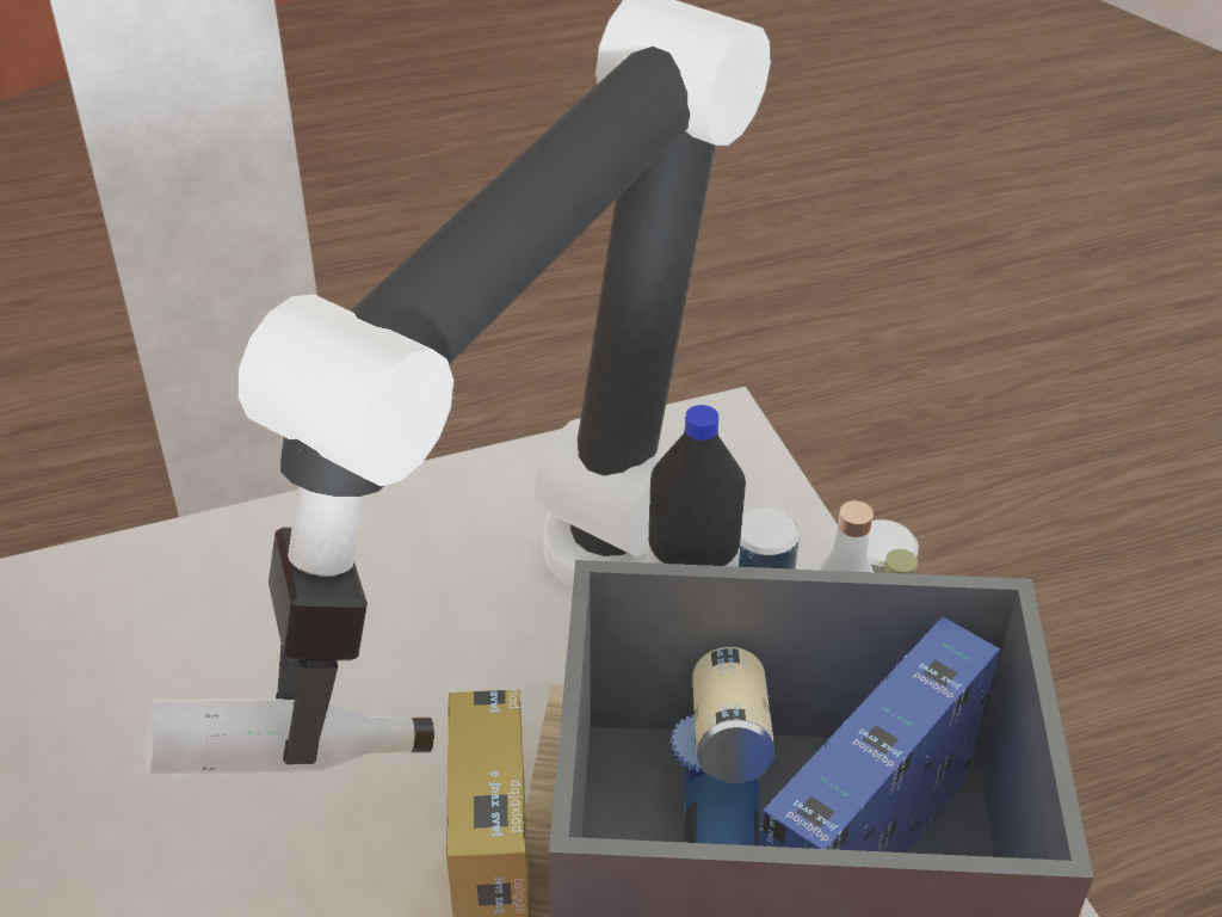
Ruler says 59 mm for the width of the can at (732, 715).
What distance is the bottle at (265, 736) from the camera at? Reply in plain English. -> Depth: 1169 mm.
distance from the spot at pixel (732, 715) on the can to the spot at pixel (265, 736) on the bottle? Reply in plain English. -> Straight line: 359 mm.
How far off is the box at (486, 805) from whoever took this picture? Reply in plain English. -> 1108 mm.
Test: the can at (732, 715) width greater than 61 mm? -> no
